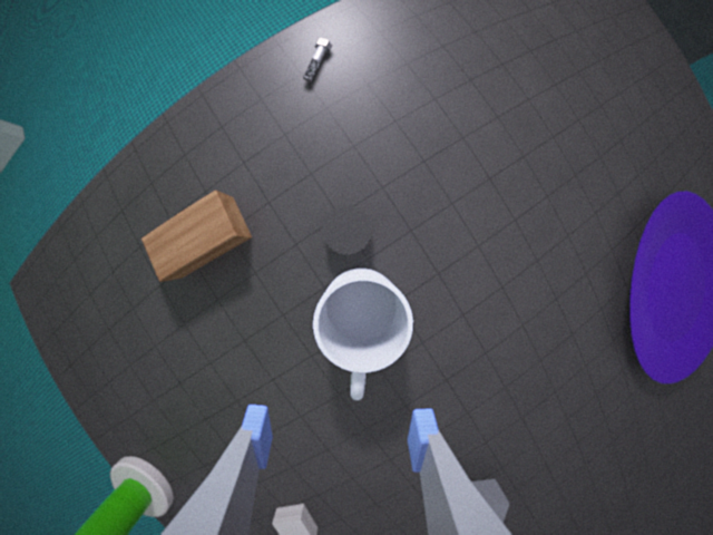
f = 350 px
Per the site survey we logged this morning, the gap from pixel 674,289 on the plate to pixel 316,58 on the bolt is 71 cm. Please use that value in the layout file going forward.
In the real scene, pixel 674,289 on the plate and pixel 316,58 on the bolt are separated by 71 cm, point to point.
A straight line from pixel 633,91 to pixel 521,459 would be 67.2 cm long.
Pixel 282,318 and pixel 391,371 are 16.3 cm apart.
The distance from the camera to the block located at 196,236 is 37.8 cm.
